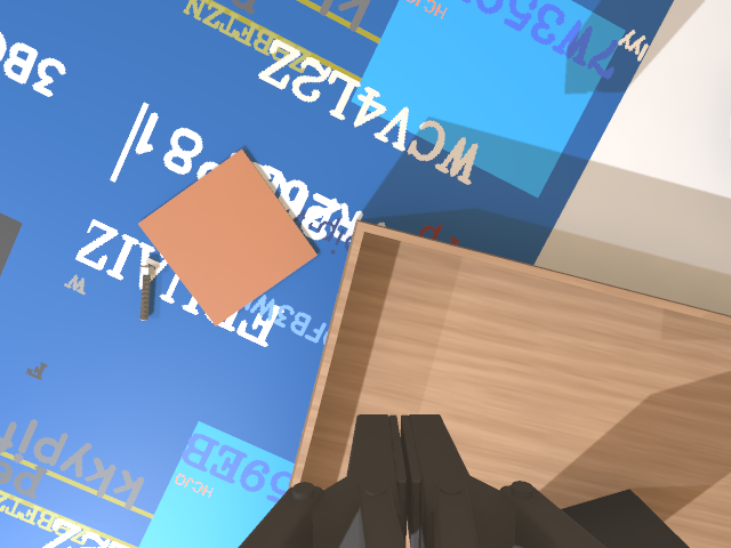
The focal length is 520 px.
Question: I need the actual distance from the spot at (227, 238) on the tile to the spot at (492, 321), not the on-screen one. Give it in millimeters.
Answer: 143 millimeters

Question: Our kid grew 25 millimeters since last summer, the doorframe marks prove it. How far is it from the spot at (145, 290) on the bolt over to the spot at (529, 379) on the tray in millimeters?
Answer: 204 millimeters

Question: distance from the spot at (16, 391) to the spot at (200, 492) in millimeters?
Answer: 109 millimeters

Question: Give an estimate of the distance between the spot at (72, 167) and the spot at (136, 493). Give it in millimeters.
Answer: 173 millimeters

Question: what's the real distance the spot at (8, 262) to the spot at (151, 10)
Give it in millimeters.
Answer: 143 millimeters

